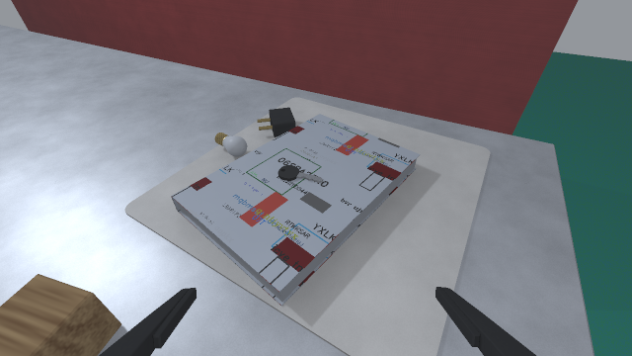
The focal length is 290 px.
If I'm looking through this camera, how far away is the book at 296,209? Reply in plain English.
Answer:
The distance between the lens and the book at 296,209 is 23.8 centimetres.
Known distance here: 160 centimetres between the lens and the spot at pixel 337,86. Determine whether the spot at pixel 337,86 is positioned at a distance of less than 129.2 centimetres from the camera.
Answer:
no
